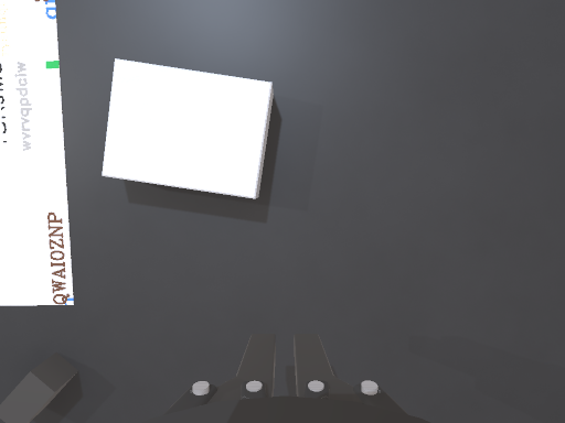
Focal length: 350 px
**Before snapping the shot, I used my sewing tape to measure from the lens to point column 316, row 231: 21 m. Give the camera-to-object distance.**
It looks closer to 20.8 cm, so I'd double-check that 21 m.

